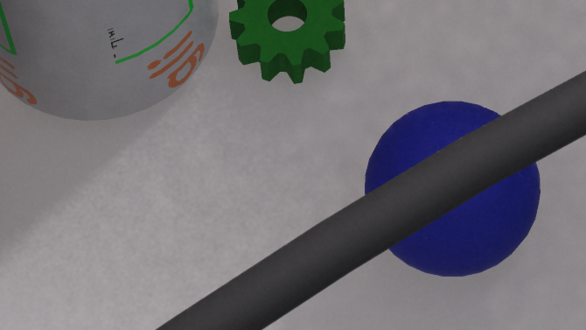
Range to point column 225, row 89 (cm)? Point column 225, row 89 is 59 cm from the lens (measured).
59 cm
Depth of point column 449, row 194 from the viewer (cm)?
32 cm
